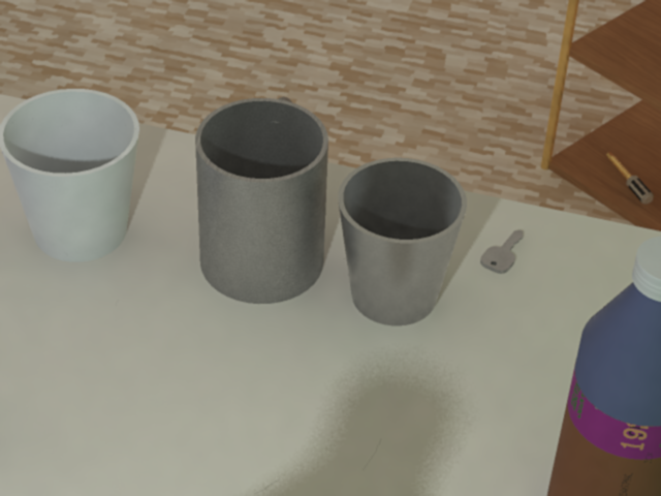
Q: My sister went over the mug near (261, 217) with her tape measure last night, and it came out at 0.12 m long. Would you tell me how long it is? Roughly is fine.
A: 0.12 m
